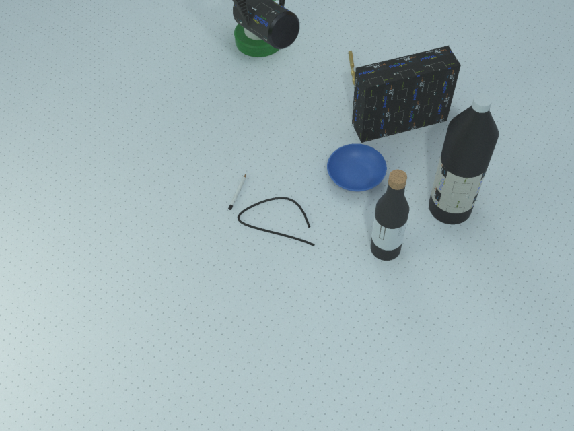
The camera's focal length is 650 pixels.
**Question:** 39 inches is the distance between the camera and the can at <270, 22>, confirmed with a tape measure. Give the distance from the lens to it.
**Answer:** 39 inches.

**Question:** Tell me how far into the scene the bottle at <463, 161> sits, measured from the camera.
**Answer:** Depth: 40.8 inches.

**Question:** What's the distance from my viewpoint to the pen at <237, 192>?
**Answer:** The camera is 48.6 inches from the pen at <237, 192>.

